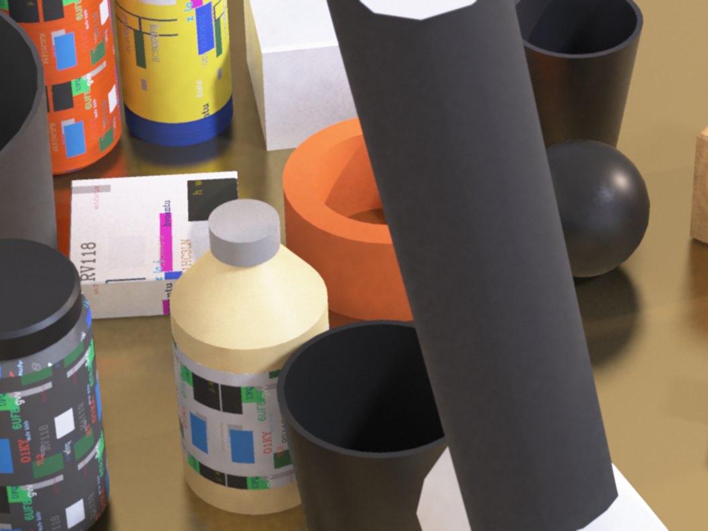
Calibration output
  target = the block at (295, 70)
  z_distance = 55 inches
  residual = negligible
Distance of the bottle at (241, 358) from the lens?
46 inches
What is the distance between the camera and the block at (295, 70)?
55 inches
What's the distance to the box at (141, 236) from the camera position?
53 inches
